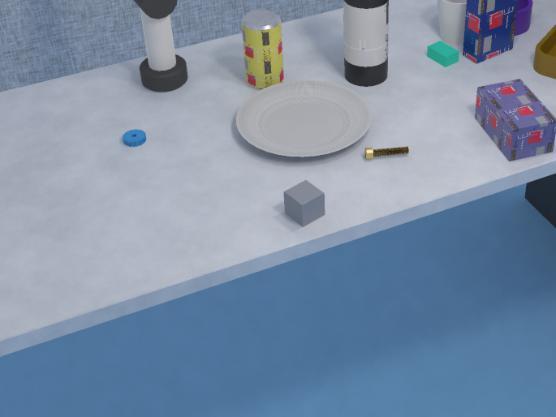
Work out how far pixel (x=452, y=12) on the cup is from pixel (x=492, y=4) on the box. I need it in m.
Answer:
0.09 m
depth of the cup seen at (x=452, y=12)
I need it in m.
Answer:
1.74 m
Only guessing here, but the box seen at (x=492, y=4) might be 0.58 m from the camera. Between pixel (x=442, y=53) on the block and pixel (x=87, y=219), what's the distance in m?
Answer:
0.69 m
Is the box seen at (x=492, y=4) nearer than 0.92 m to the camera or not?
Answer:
no
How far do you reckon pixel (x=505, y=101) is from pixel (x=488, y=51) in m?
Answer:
0.23 m
